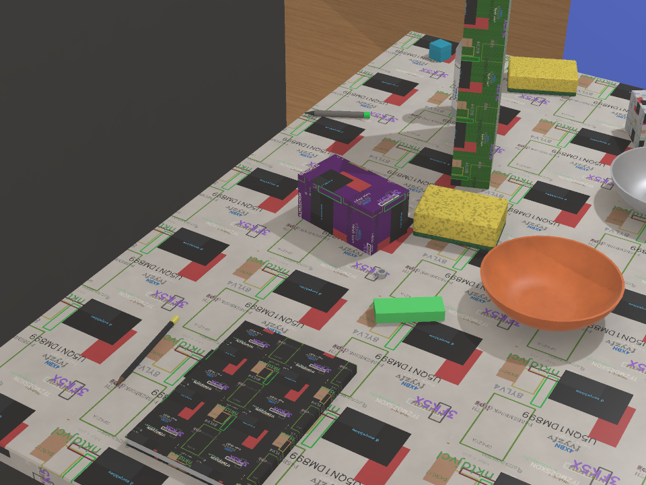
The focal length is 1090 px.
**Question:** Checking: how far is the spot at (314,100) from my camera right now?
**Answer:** 3396 millimetres

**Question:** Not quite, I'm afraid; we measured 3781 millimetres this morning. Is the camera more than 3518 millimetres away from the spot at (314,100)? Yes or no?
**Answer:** yes

